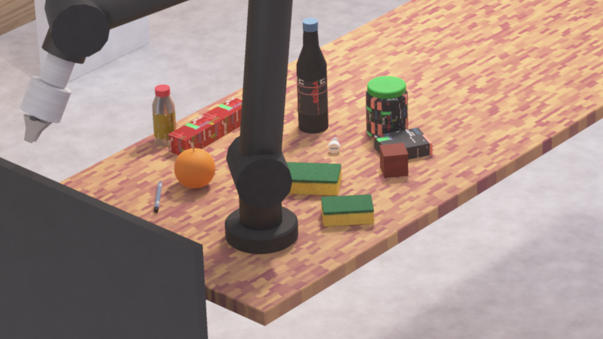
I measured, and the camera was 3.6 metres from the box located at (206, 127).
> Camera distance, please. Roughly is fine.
Depth: 3.6 metres.
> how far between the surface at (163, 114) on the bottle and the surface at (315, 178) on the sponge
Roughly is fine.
0.3 metres
